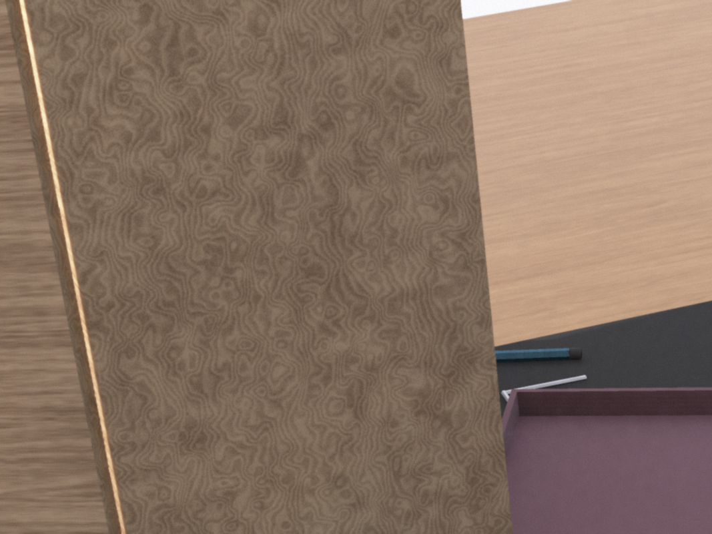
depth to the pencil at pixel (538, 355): 125.4 centimeters
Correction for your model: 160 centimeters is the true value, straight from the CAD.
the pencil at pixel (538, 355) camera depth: 160 centimeters
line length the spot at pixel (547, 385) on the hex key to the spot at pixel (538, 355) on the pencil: 5.9 centimeters
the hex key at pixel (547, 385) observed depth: 154.7 centimeters
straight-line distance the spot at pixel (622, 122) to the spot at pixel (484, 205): 86.2 centimeters
